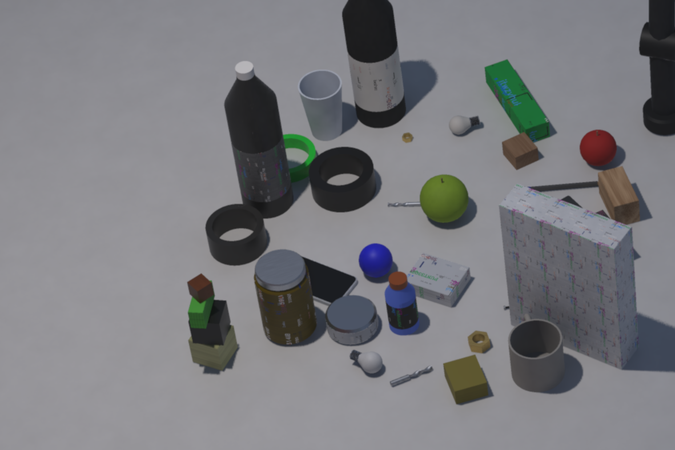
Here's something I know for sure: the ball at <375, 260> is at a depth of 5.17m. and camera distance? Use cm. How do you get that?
Distance from the camera = 517.0 cm (as stated)
No estimate is needed, so the answer is 517.0 cm.
